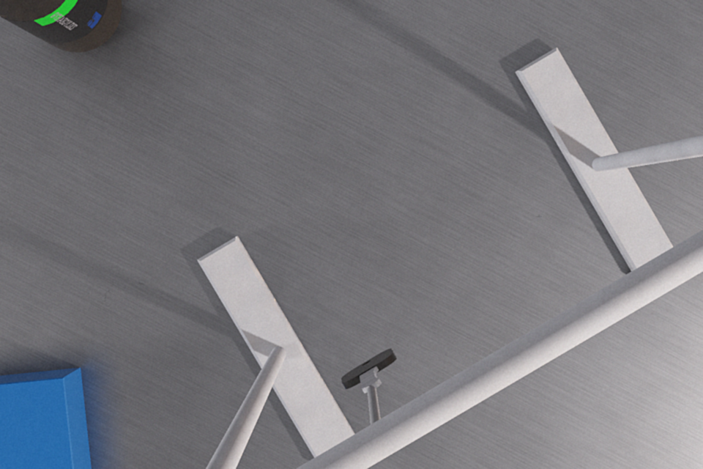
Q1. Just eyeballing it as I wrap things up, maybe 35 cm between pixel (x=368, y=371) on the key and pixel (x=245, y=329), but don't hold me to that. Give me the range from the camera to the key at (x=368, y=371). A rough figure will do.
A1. 39 cm

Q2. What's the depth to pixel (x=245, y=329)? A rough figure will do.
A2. 69 cm

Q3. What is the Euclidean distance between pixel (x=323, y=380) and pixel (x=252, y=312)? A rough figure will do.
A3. 7 cm

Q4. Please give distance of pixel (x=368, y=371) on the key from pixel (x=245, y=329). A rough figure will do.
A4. 31 cm

